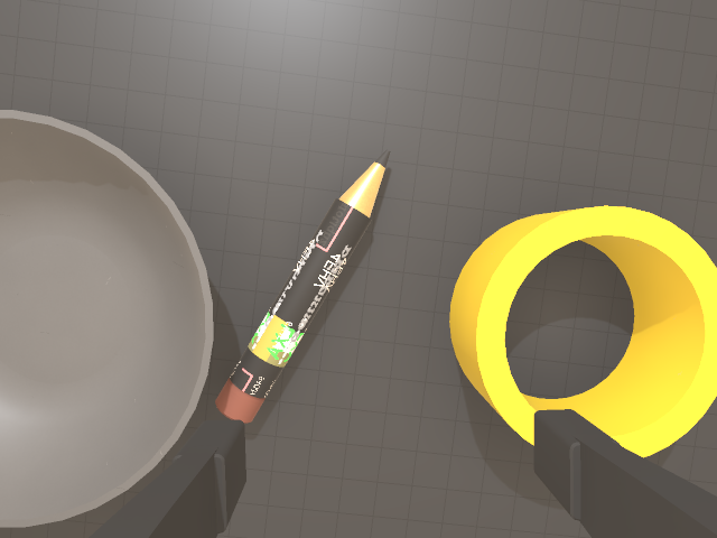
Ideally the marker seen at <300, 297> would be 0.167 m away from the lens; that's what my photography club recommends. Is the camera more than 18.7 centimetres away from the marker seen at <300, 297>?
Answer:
yes
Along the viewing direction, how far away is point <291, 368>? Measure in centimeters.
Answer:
24.2 centimetres
